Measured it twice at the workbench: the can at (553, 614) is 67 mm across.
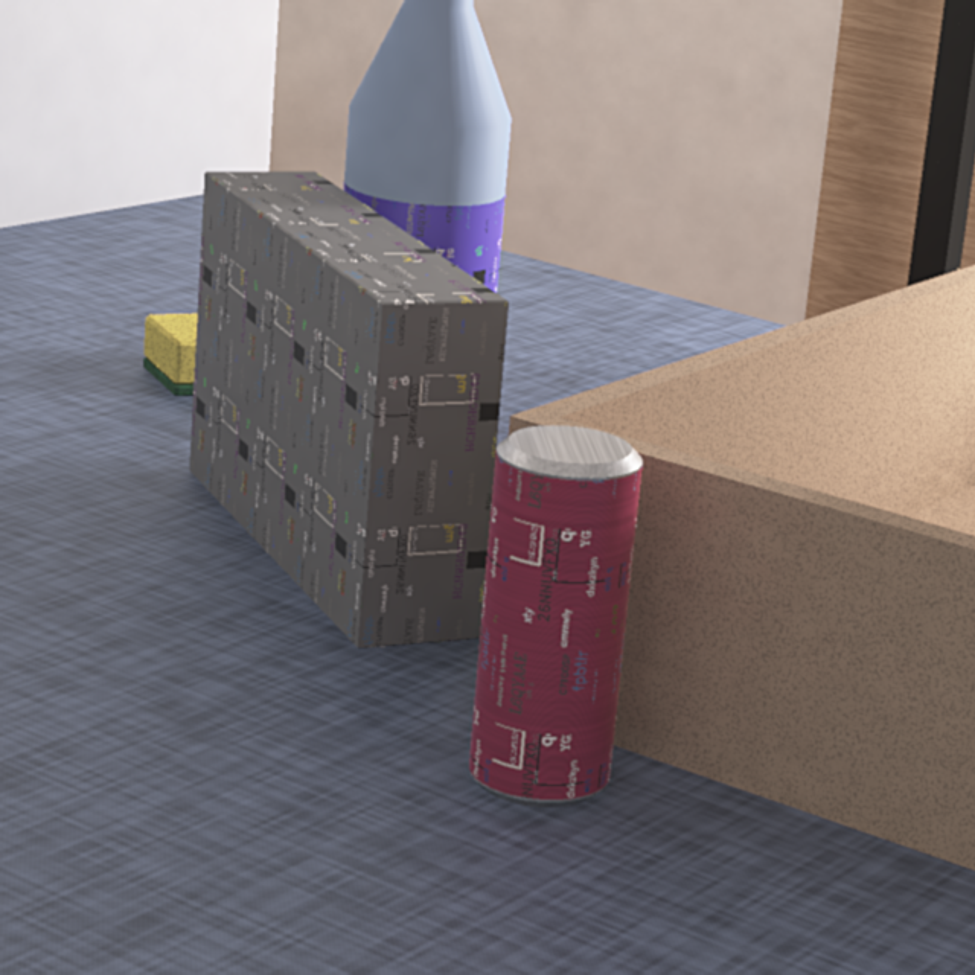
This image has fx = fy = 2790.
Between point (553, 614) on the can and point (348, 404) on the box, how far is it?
about 252 mm
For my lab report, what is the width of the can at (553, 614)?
67 mm
